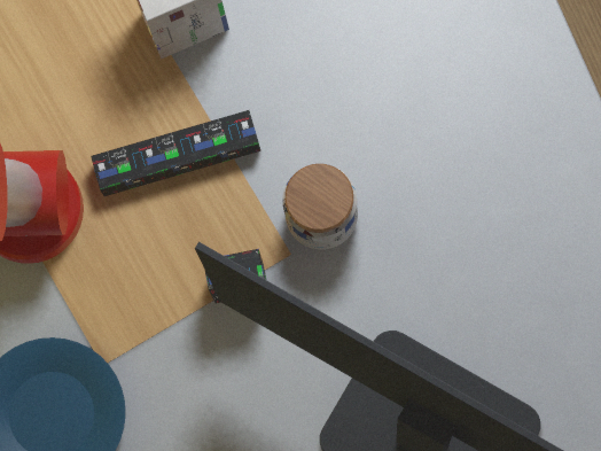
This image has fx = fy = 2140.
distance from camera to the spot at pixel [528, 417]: 2.49 m
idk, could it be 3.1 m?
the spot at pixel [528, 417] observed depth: 2.49 m
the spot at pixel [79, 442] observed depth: 2.51 m
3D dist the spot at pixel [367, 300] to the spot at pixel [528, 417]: 0.23 m
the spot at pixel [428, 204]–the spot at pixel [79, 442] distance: 0.5 m
